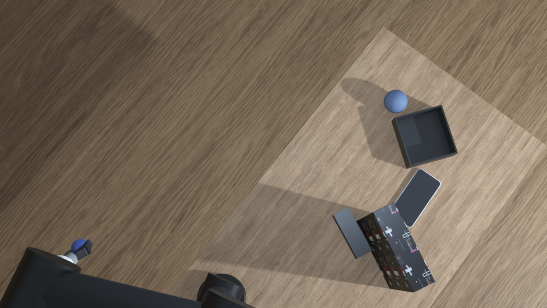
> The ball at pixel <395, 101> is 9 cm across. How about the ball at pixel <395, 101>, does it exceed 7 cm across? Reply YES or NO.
YES
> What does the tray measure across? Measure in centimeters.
22 cm
